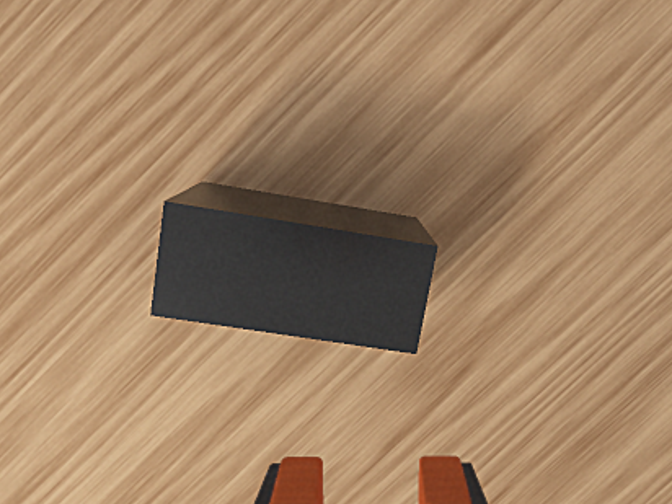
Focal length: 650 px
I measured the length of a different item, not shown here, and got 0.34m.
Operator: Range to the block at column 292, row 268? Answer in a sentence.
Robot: The depth is 0.227m.
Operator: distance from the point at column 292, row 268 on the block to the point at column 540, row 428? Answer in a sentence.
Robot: I get 0.161m.
